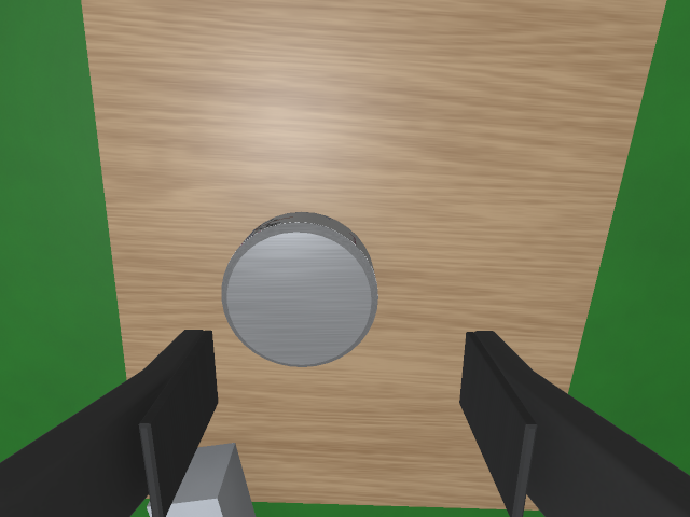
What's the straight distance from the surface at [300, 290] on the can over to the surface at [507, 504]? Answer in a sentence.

The surface at [300, 290] on the can and the surface at [507, 504] are 157 millimeters apart.

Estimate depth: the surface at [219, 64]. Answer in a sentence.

The depth of the surface at [219, 64] is 223 millimeters.

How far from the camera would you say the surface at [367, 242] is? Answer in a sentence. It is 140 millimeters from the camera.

The depth of the surface at [367, 242] is 140 millimeters.

